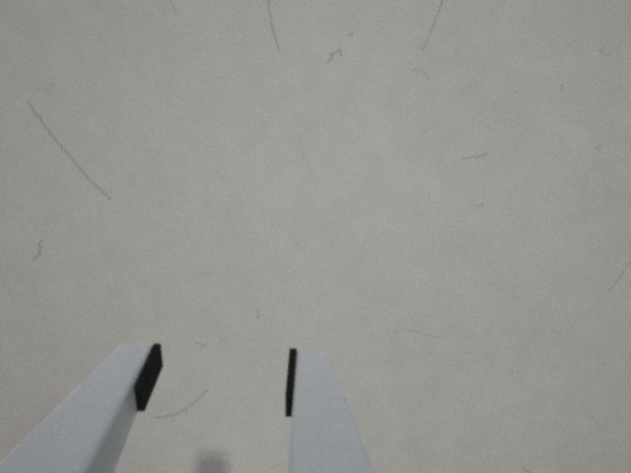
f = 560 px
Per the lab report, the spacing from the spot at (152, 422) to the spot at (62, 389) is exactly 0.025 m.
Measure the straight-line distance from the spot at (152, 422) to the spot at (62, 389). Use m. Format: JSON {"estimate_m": 0.025}
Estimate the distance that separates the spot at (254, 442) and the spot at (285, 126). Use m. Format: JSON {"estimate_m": 0.09}
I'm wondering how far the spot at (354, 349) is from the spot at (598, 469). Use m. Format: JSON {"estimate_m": 0.1}
